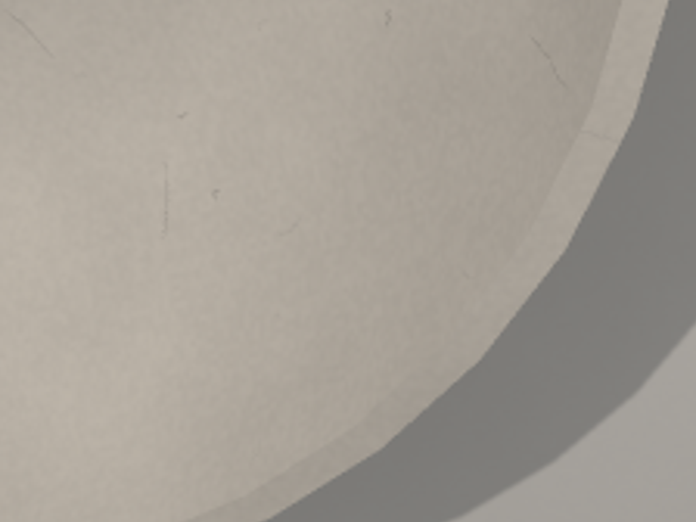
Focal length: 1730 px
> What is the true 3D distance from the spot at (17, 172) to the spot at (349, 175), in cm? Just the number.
3.1
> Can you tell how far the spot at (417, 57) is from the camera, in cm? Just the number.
13.4
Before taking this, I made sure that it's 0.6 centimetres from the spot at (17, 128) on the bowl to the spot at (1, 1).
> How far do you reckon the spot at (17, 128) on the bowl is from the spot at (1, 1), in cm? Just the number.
0.6
